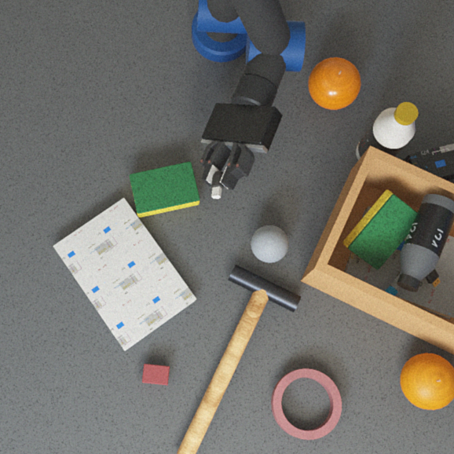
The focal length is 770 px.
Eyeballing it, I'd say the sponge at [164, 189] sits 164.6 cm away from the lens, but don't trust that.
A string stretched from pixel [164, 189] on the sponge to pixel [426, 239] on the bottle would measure 39.1 cm.
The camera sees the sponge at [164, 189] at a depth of 119 cm.
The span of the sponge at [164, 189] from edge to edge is 9.7 cm.
